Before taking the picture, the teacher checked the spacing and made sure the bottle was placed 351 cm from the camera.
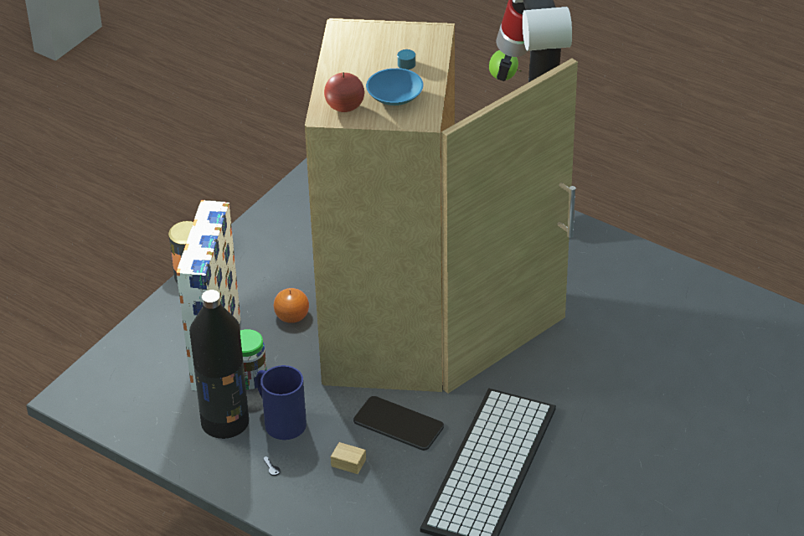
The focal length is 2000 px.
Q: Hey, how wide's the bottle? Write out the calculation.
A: Distance from the camera ≈ 351.0 cm (from the question)
Edge pixels: (193, 367), (242, 361)
Size in the image = √((242 - 193)² + (367 - 361)²) = 49 px
Real size = distance from the camera · size in the image / focal length = 351.0 · 49 / 2000 = 8.6 cm
